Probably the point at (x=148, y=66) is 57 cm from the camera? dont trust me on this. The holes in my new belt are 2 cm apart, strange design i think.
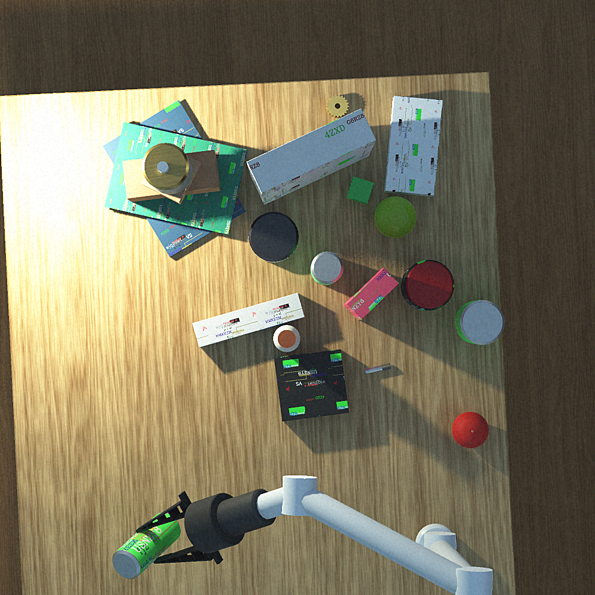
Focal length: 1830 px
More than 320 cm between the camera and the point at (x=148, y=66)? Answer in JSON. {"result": true}
